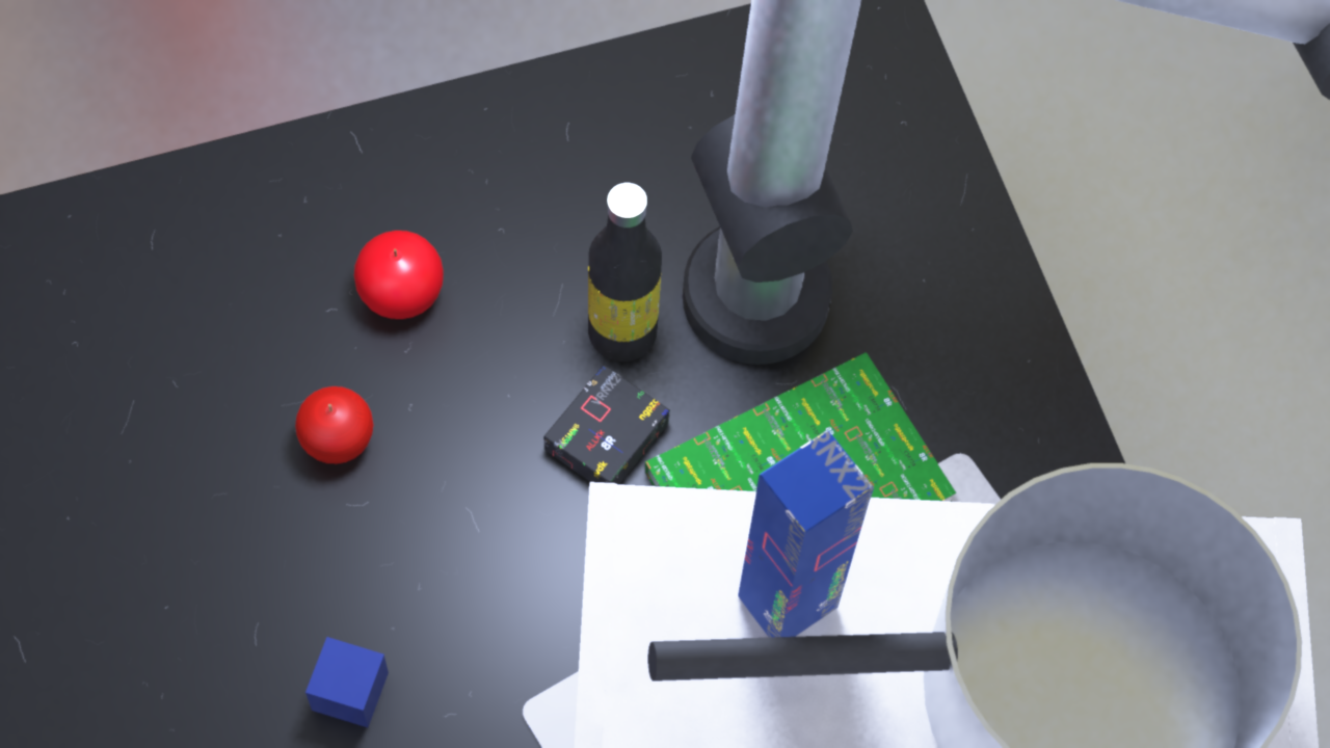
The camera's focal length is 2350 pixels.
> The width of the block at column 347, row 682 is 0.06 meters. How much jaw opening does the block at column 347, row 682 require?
0.06 meters
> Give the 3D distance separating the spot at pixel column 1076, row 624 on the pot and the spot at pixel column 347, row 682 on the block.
0.71 meters
